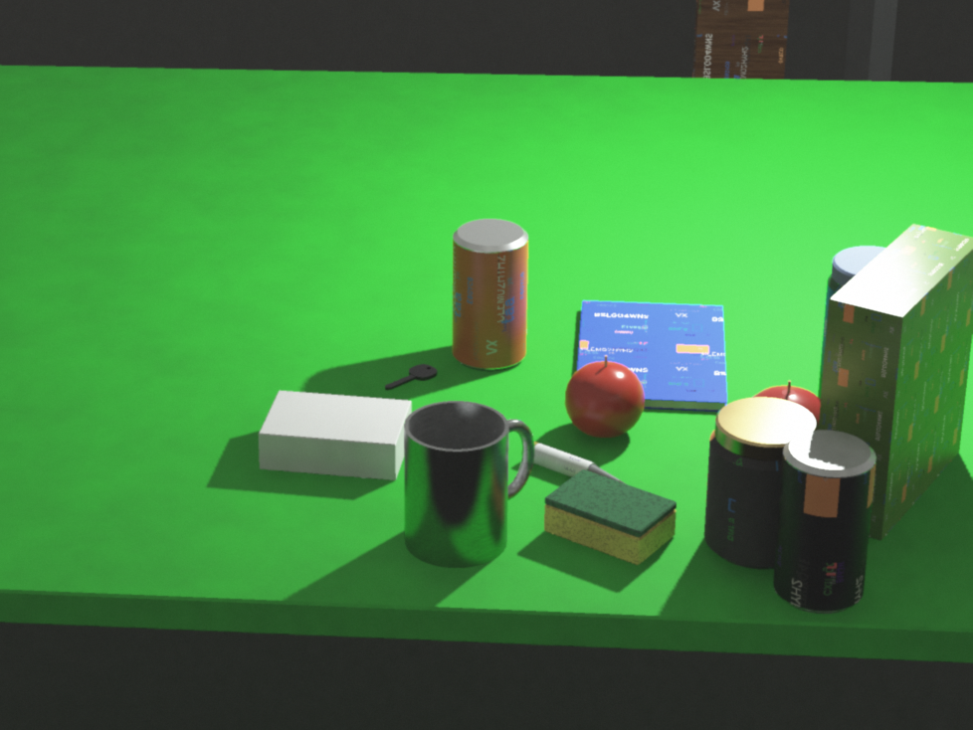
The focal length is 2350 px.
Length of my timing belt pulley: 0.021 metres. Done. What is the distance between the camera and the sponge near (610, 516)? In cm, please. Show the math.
True span ≈ 9.9 cm
Edge pixels: (547, 495), (669, 537)
Apparent span = sqrt((669 - 547)^2 + (537 - 495)^2) = 129 px
Distance from the camera = focal length * true span / apparent span = 2350 * 9.9 / 129 = 180.3 cm
